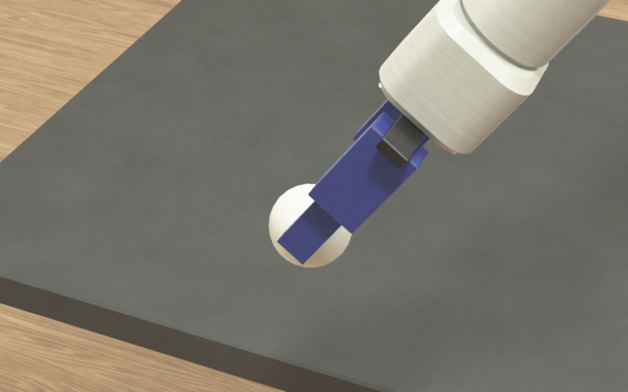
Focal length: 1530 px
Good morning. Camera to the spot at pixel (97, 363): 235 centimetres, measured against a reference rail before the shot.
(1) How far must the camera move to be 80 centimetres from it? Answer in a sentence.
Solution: That would be 155 centimetres.
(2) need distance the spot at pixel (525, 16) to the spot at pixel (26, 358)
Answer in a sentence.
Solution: I get 176 centimetres.
